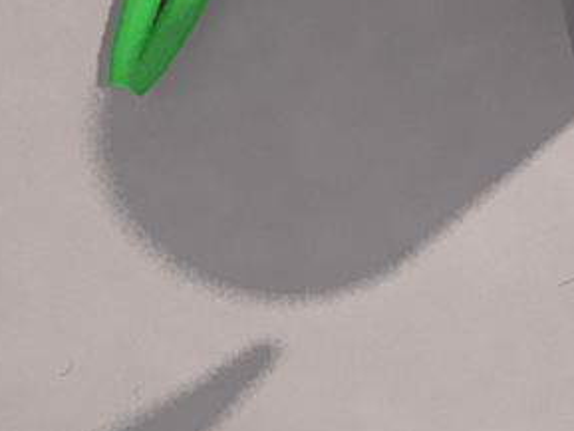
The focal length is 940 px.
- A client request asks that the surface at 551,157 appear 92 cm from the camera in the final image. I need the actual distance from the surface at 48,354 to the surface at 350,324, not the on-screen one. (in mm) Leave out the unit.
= 70
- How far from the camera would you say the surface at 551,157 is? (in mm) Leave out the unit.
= 191
